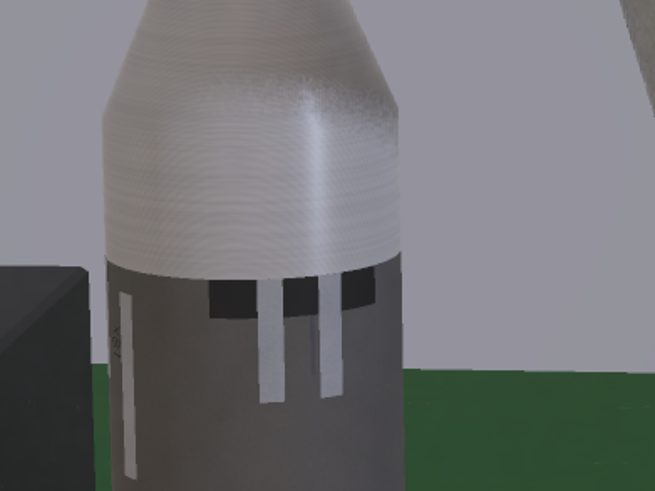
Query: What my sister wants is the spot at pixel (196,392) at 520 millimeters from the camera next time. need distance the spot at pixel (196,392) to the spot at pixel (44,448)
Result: ~1204 millimeters
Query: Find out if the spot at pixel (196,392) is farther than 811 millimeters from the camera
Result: Yes
